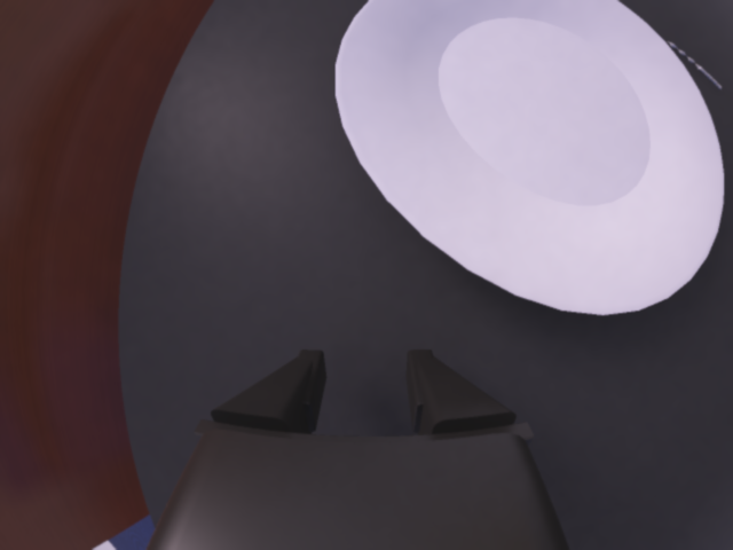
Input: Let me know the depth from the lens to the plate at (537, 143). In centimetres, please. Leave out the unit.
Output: 10.8
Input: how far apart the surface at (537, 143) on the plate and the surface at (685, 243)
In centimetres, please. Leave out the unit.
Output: 8.6
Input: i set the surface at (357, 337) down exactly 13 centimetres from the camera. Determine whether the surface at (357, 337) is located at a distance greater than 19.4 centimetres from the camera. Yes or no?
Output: No.
